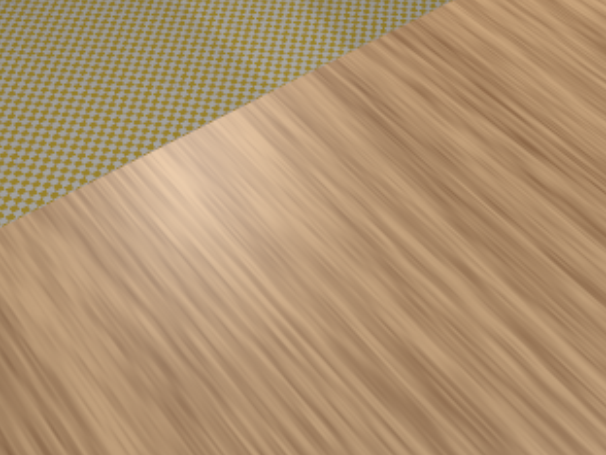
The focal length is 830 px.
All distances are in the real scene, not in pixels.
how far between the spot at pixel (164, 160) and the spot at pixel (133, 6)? 124.6 centimeters.
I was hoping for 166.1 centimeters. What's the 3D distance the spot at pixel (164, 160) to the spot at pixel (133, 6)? 124.6 centimeters.
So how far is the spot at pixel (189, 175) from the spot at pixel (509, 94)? 14.6 centimeters.
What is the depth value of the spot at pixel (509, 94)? 37.3 centimeters.
